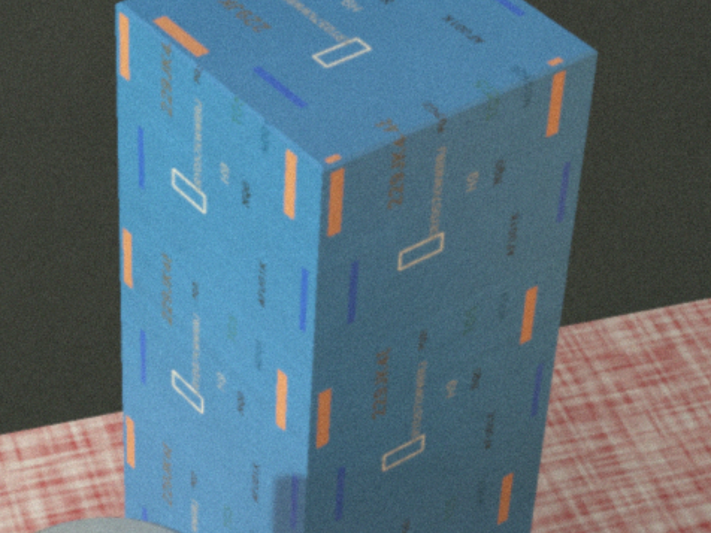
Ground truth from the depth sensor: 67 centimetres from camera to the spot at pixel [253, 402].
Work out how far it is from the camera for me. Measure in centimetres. The depth is 67 centimetres.
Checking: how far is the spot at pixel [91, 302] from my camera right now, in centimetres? The camera is 147.3 centimetres from the spot at pixel [91, 302].
